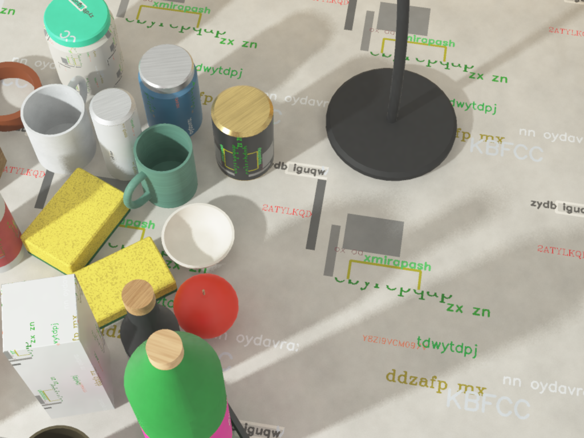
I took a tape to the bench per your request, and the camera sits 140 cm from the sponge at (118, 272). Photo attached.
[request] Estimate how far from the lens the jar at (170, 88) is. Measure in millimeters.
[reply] The scene depth at the jar at (170, 88) is 1414mm.
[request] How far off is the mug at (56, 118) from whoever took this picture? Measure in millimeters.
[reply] The depth of the mug at (56, 118) is 1531mm.
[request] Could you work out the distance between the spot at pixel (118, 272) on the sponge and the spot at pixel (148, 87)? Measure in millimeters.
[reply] Straight-line distance, the spot at pixel (118, 272) on the sponge to the spot at pixel (148, 87): 272mm.
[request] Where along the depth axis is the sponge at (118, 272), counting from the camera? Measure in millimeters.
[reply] The z-distance from the camera to the sponge at (118, 272) is 1400mm.
